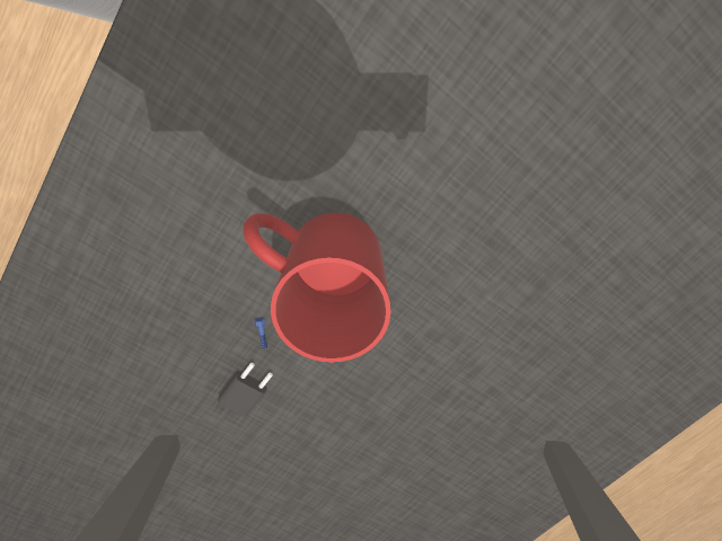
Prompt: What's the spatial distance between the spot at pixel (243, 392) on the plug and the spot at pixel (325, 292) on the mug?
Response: approx. 124mm

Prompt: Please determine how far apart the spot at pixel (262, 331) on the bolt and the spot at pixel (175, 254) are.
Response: approx. 96mm

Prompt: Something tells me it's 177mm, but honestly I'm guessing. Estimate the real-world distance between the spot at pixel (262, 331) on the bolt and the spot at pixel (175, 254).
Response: approx. 96mm

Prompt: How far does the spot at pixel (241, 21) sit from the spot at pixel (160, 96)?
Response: approx. 76mm

